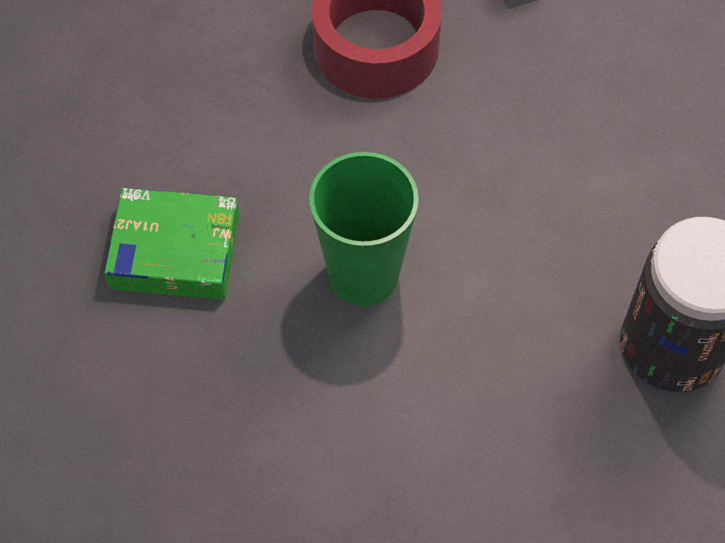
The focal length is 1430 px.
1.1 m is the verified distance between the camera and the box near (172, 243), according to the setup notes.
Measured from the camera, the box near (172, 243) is 1.1 m away.
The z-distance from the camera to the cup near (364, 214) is 1.091 m.
